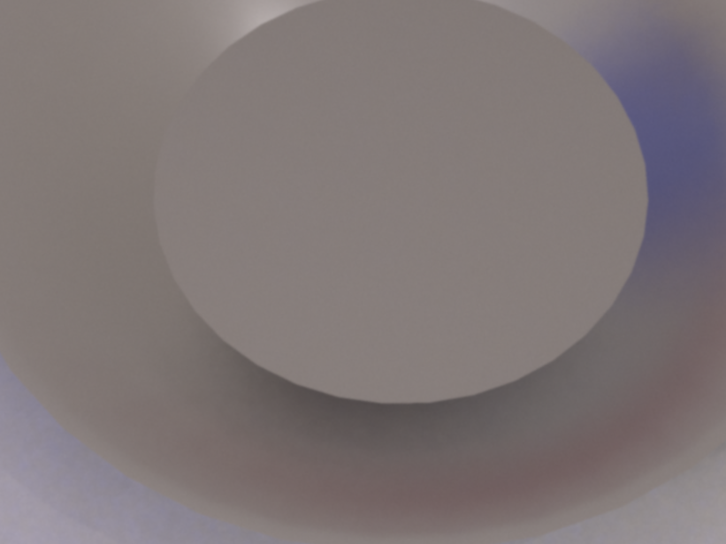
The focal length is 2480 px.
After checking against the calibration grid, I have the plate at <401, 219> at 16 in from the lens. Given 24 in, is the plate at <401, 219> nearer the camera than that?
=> Yep.
